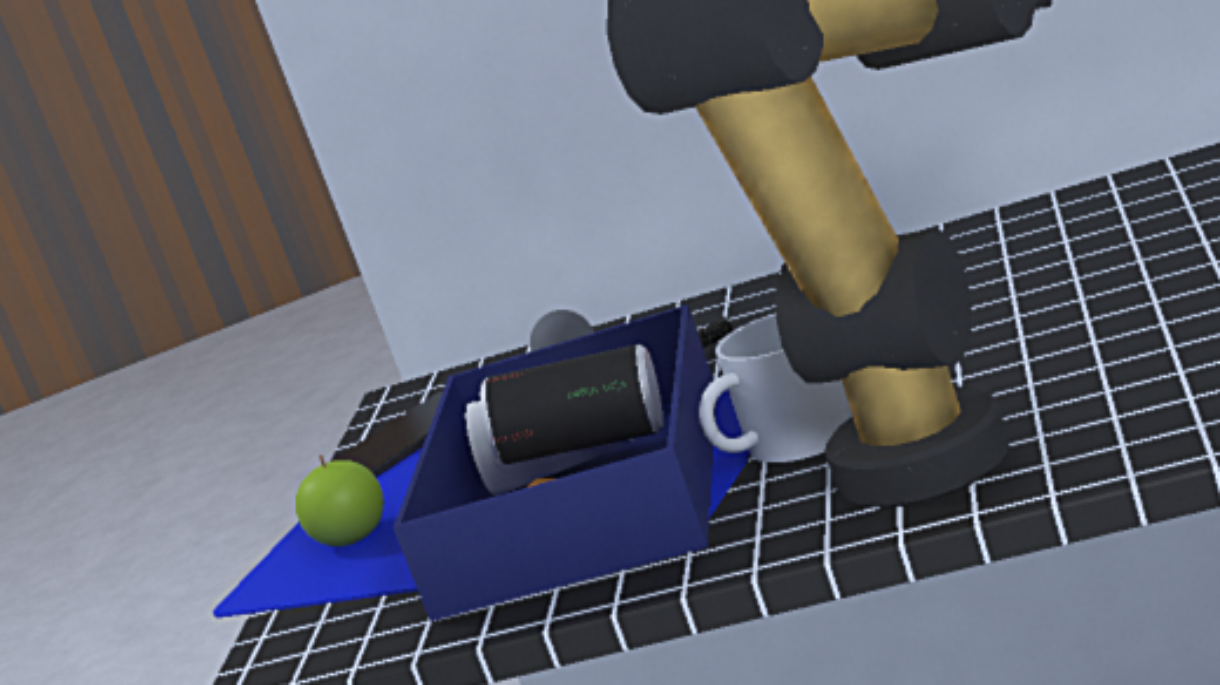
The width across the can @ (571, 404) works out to 6cm.
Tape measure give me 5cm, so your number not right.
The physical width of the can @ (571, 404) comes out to 5cm.
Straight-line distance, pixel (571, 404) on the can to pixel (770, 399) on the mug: 11cm.
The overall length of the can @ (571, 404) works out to 10cm.
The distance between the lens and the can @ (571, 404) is 129cm.
